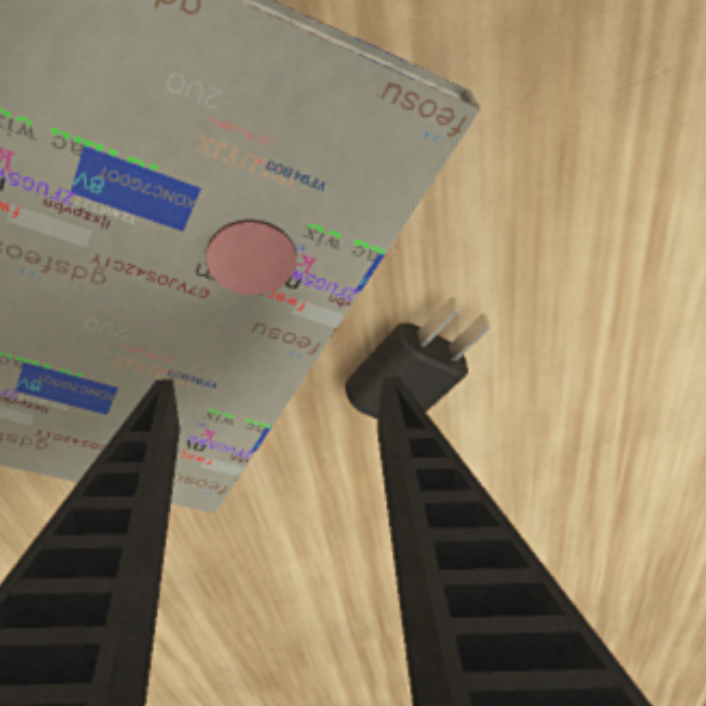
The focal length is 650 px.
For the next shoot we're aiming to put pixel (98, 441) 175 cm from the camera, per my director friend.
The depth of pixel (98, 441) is 23 cm.
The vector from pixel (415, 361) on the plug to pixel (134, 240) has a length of 9 cm.
